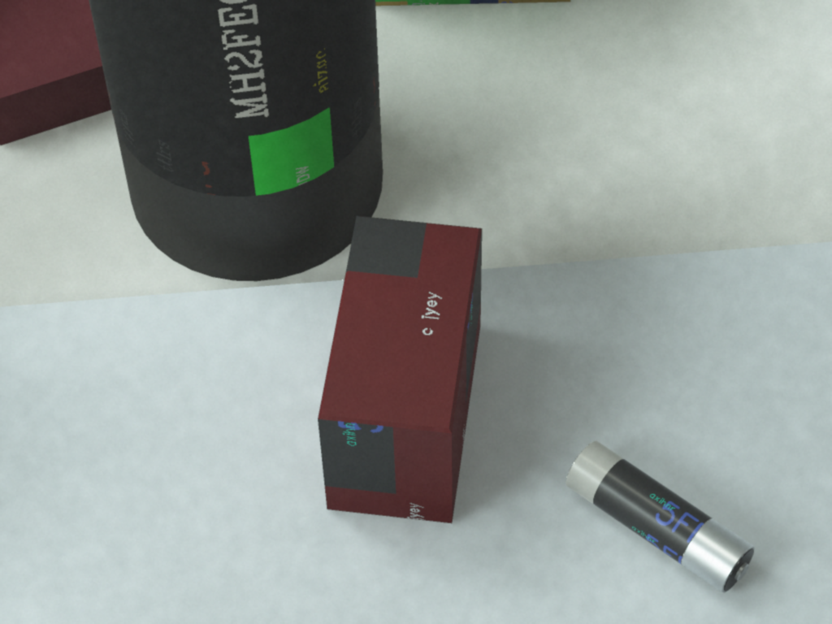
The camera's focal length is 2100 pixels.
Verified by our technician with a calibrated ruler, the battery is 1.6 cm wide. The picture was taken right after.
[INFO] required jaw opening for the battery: 1.6 cm
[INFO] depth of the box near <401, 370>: 59.1 cm
